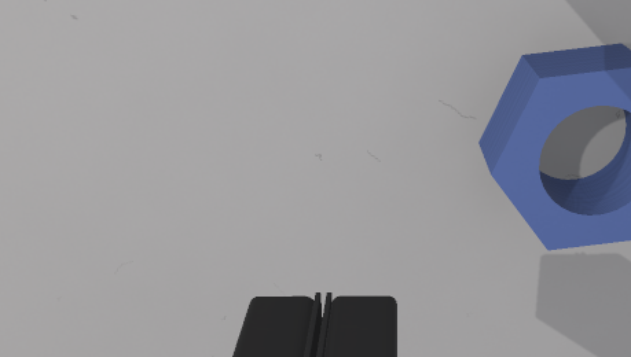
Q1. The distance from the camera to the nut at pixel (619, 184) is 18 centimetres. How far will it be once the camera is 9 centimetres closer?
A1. 9 centimetres

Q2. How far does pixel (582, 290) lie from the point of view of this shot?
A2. 20.5 centimetres

